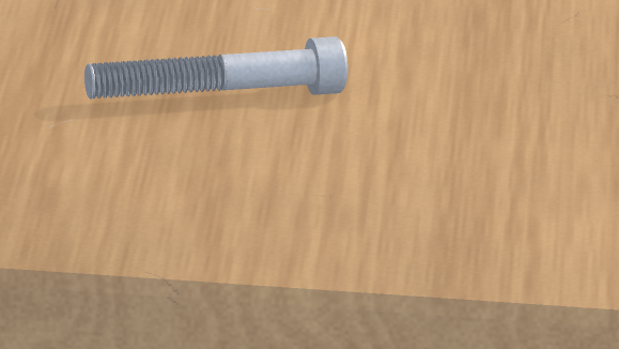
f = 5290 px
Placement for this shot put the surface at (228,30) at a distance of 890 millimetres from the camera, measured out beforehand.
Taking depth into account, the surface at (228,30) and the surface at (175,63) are 35 millimetres apart.
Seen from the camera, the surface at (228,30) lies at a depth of 890 millimetres.
